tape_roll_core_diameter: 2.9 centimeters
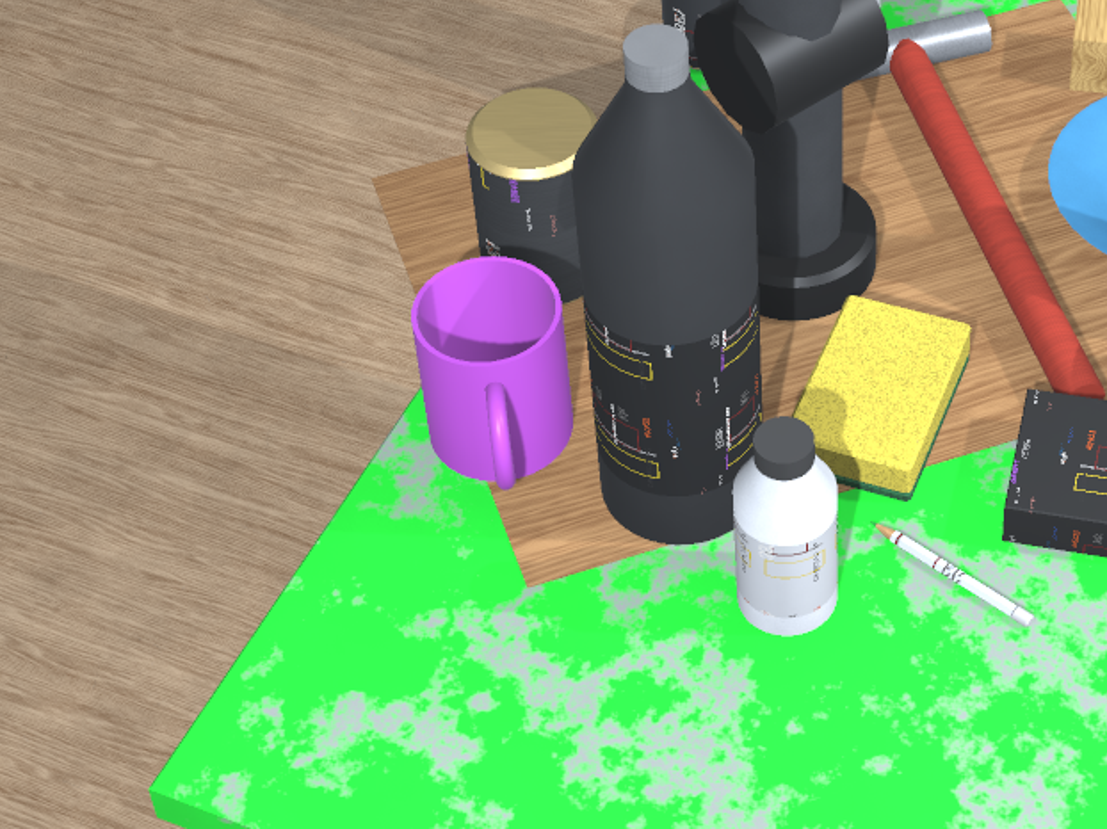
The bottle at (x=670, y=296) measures 8 centimeters across.
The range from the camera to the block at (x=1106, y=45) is 165 centimeters.
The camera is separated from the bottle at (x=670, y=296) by 130 centimeters.
